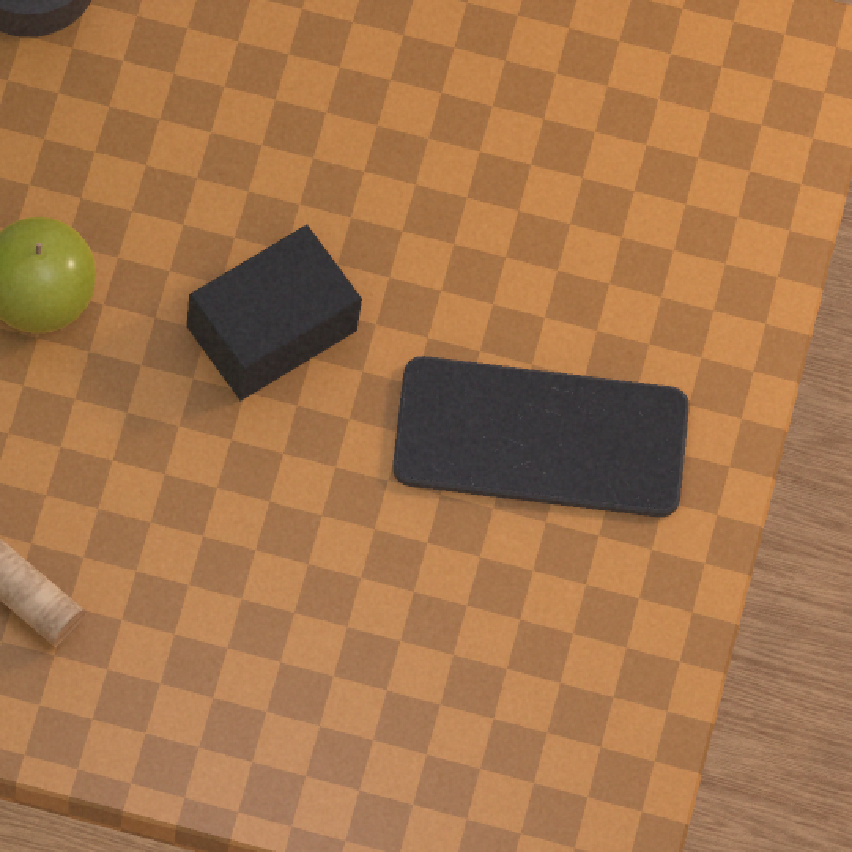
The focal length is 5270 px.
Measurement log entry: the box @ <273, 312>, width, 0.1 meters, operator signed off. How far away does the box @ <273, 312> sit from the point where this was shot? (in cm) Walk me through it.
True span = 10.0 cm, as given
Edge pixels: (207, 352), (340, 271)
Apparent span = √((340 - 207)² + (352 - 271)²) = 156 px
Distance from the camera = focal length · true span / apparent span = 5270 · 10.0 / 156 = 337.8 cm
